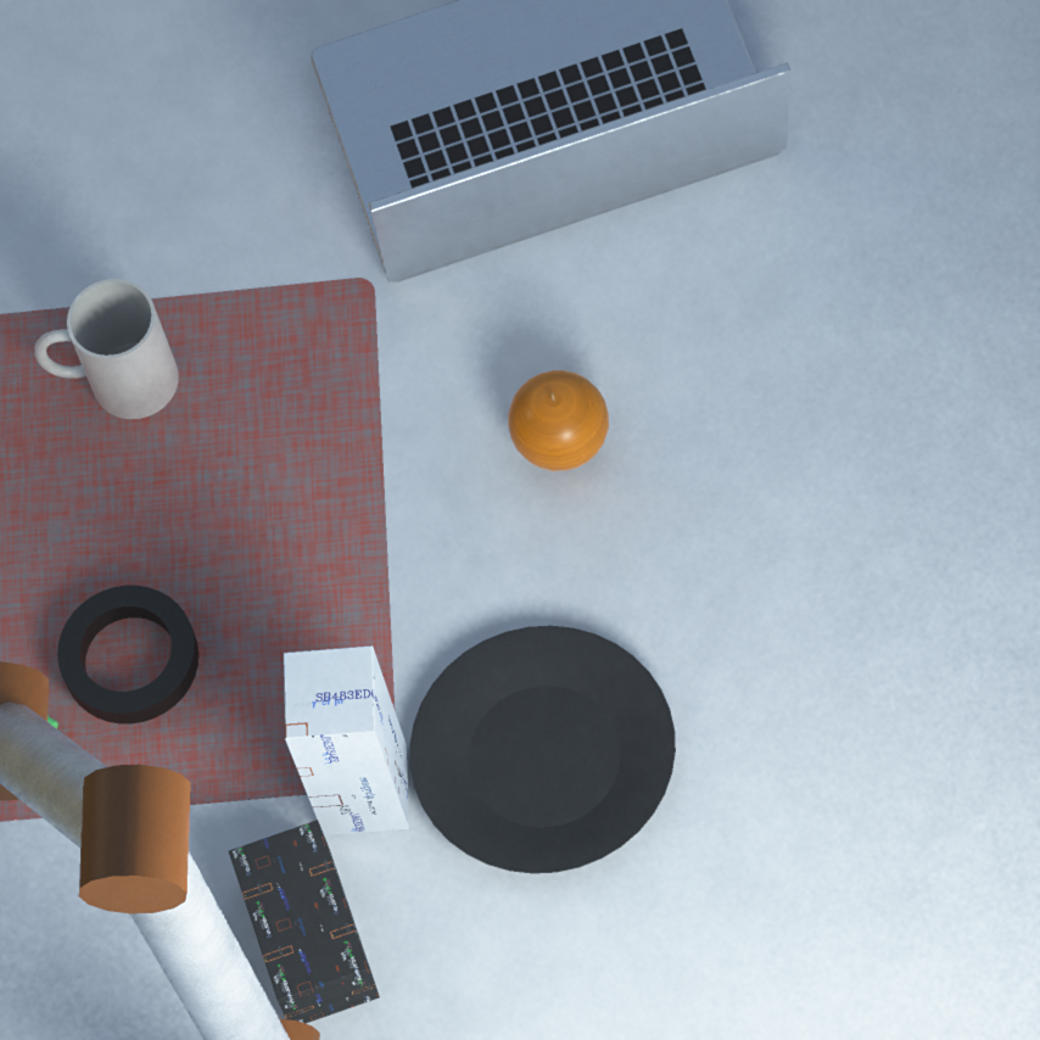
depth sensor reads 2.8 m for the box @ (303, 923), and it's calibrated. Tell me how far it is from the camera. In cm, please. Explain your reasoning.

Depth ≈ 280.0 cm (given)
So the depth is 280.0 cm.
